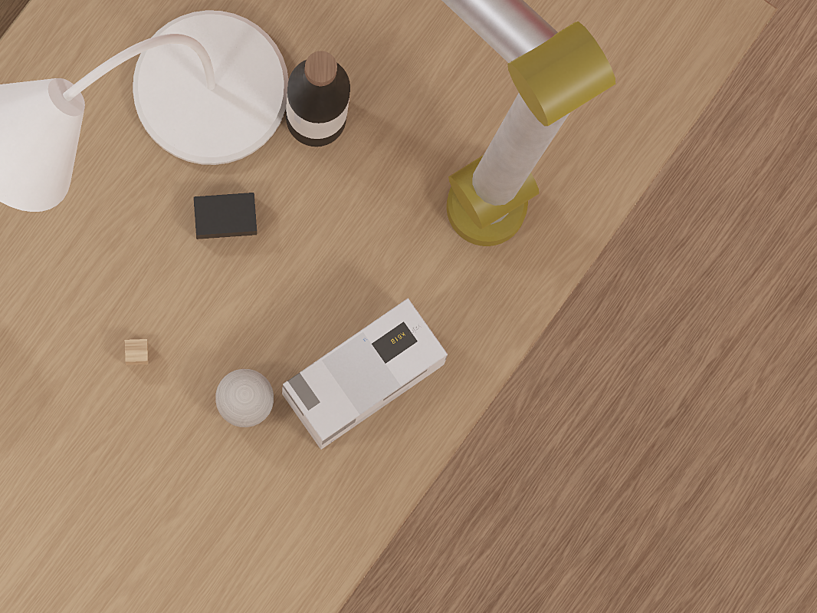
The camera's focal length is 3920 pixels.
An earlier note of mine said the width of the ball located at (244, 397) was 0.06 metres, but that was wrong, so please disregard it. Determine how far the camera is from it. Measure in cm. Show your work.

Real span ≈ 5.5 cm
Endpoints: (215, 398), (273, 398)
Apparent span = 273 − 215 = 58 px
Depth = focal length × real span / apparent span = 3920 × 5.5 / 58 = 371.7 cm
